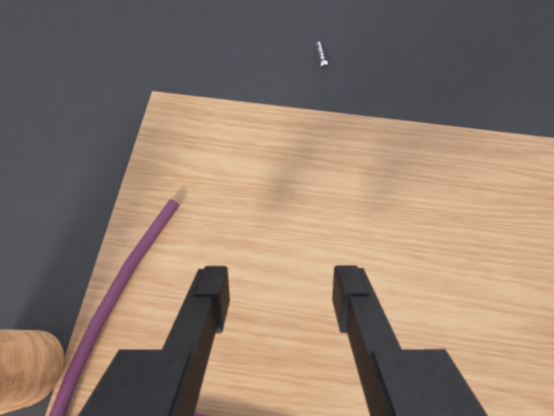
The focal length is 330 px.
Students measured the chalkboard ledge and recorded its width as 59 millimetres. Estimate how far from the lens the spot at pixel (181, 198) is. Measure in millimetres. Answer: 190 millimetres.
